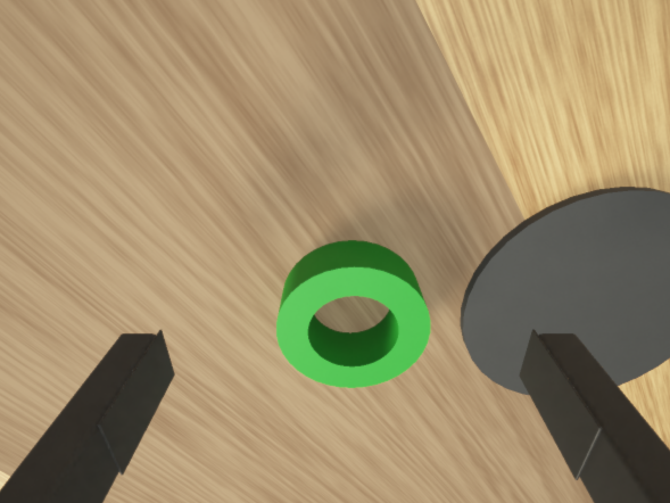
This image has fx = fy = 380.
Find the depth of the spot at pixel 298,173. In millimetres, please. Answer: 124
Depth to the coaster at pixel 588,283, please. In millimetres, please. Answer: 142
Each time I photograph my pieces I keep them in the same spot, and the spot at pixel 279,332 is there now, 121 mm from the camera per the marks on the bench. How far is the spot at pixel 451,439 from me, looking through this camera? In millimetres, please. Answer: 175
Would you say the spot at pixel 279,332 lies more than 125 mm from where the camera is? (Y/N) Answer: N
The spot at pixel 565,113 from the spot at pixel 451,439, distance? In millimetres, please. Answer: 143
